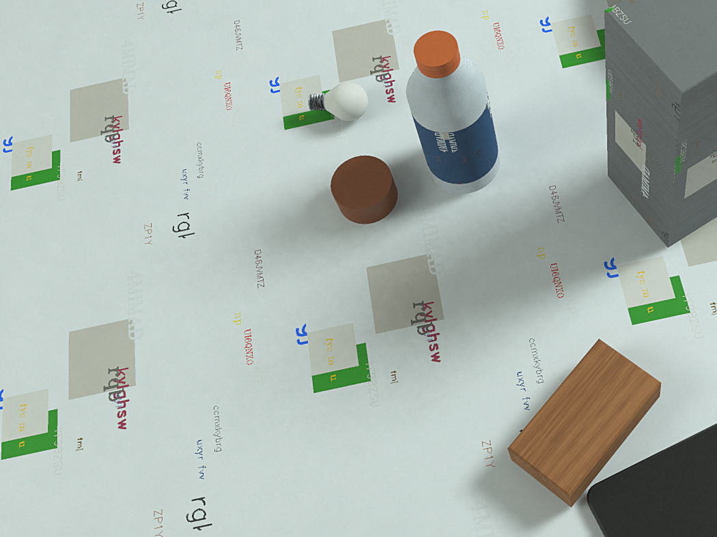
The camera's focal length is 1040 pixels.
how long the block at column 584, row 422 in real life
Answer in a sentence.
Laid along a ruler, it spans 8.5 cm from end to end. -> It's 8.5 cm long.
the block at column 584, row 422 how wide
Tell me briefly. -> 4.6 cm wide.
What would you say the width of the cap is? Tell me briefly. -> 3.9 cm
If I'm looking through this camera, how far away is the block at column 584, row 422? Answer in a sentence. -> It's 57.4 cm away.
